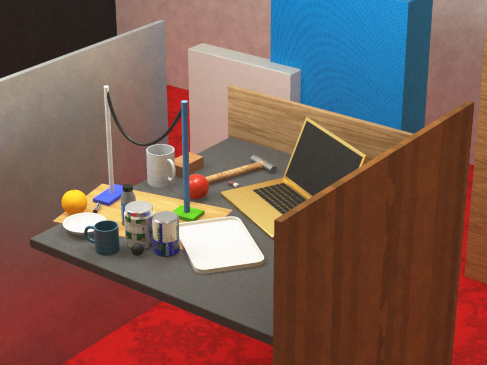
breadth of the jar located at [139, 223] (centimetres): 8
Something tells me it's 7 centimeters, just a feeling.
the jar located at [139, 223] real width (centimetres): 8
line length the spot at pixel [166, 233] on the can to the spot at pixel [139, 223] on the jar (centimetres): 9
